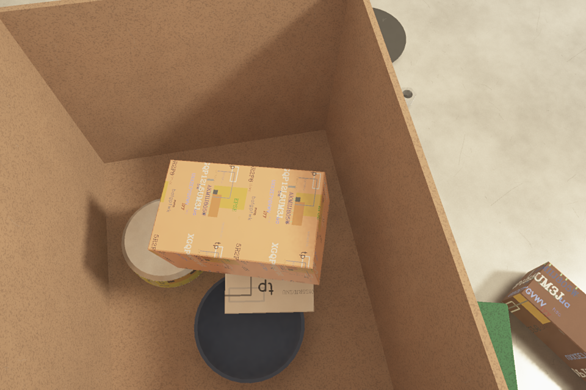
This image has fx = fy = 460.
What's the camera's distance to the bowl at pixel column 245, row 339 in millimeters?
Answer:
437 mm
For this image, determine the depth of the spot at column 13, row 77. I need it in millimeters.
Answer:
325 mm
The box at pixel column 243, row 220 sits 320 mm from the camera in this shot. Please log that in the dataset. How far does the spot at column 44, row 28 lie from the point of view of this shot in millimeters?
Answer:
317 mm
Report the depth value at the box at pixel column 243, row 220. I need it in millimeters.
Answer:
320 mm
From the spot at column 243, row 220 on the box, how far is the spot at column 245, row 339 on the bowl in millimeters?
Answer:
147 mm
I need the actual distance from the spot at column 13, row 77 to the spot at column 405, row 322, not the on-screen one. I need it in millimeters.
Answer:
321 mm
